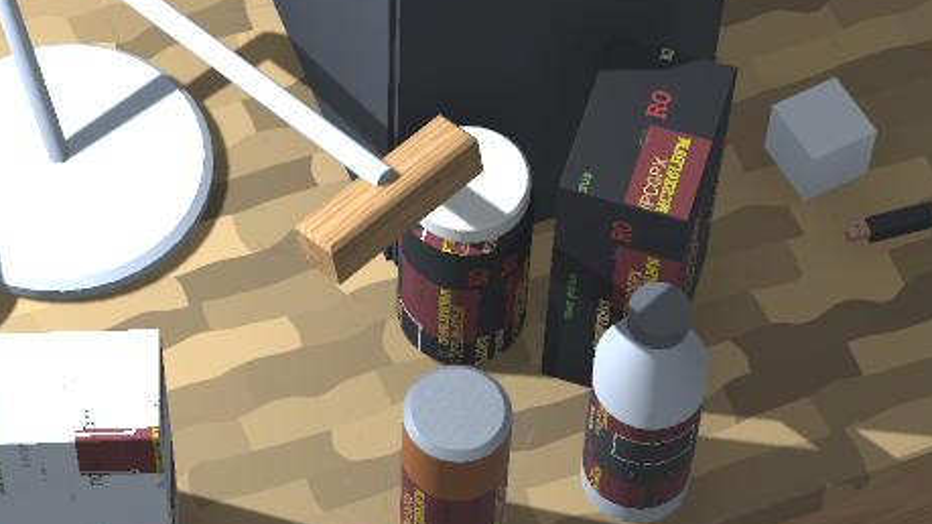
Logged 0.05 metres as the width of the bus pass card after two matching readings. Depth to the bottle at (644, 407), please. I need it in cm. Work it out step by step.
True size: about 5.5 cm
Opposite edges: (589, 394), (702, 410)
Size in the image = sqrt((702 - 589)^2 + (410 - 394)^2) = 114 px
Focal length: about 2960 px
Distance = focal length * true size / size in the image = 2960 * 5.5 / 114 = 142.8 cm
